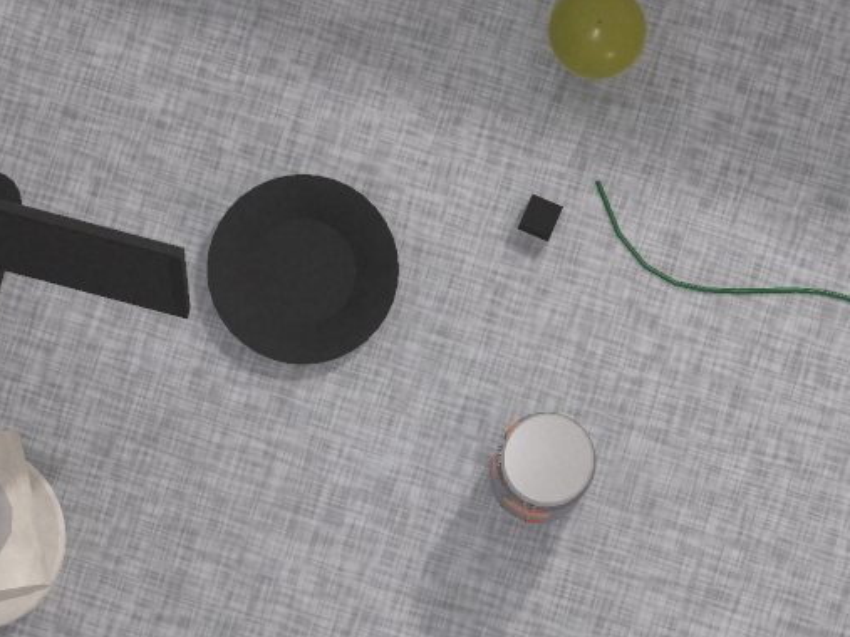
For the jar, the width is 0.07 m.
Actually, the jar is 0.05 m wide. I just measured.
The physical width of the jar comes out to 0.05 m.
